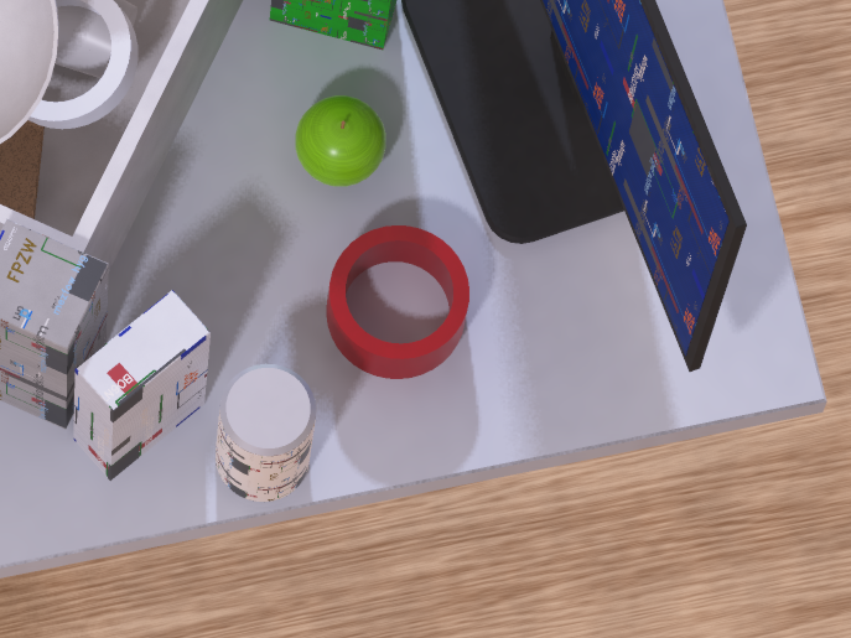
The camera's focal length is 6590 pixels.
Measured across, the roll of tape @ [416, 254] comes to 0.1m.
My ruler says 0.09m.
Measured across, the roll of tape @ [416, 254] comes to 0.09m.
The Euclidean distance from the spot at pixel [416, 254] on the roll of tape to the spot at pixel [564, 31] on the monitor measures 0.18m.
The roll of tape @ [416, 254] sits 4.36m from the camera.
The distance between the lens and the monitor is 4.32m.
